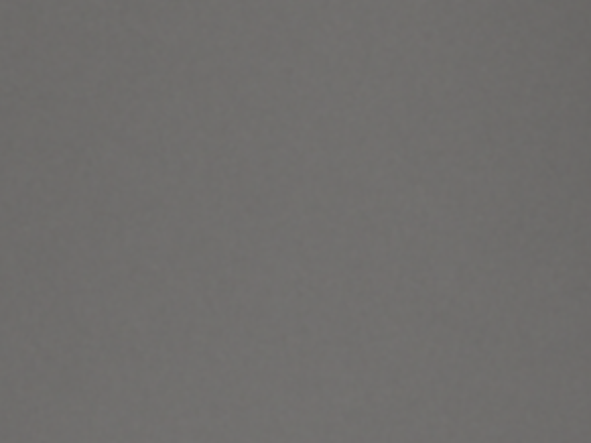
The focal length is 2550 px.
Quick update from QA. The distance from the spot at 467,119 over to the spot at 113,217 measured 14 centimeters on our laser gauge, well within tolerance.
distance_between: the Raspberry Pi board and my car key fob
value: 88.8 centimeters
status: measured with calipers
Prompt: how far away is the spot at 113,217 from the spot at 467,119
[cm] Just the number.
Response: 14

